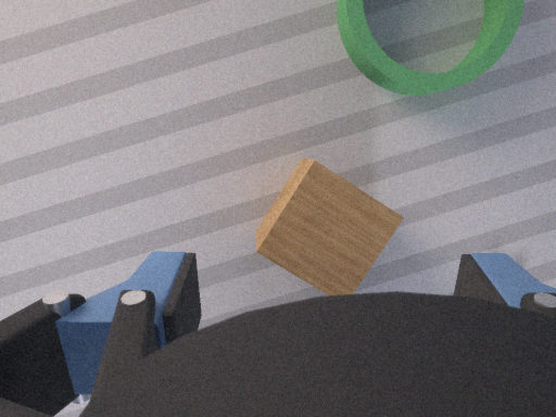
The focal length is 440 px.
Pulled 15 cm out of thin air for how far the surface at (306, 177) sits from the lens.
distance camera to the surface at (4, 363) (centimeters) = 7.5
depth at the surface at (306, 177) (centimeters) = 20.5
